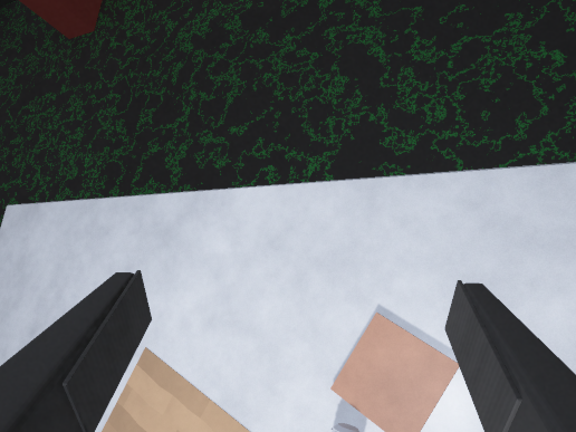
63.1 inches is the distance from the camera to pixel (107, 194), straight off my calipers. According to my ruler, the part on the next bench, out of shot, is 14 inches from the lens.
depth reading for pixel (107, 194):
63.1 inches
